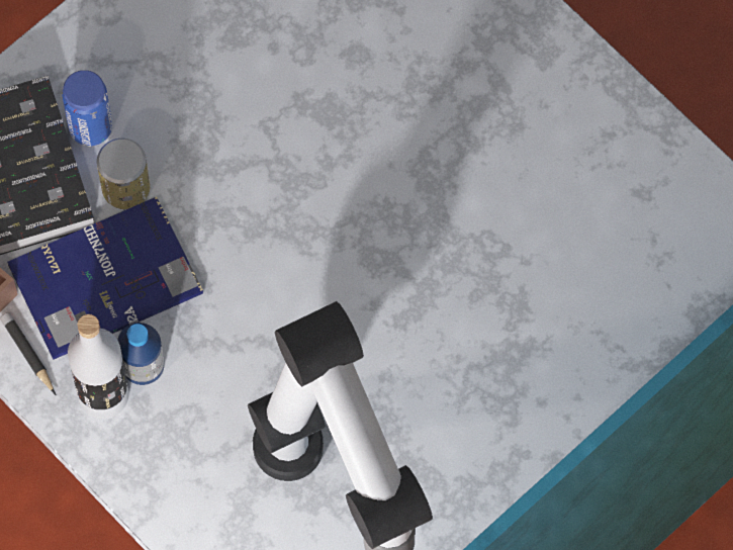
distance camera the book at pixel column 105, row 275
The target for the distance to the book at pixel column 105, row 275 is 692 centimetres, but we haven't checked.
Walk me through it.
Actual size ≈ 24.7 cm
Edge pixels: (29, 311), (179, 244)
Size in the image = √((179 - 29)² + (311 - 244)²) = 164 px
Focal length ≈ 3290 px
Depth = focal length · actual size / size in the image = 3290 · 24.7 / 164 = 495.5 cm
